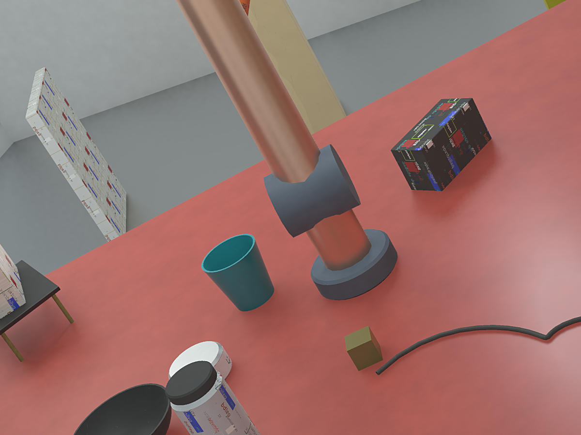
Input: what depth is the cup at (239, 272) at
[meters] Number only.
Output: 1.78
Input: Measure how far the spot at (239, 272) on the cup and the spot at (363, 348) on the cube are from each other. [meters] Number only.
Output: 0.3
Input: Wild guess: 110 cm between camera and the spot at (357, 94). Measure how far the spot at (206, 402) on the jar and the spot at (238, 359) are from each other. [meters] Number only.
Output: 0.26
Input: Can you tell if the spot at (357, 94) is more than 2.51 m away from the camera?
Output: Yes
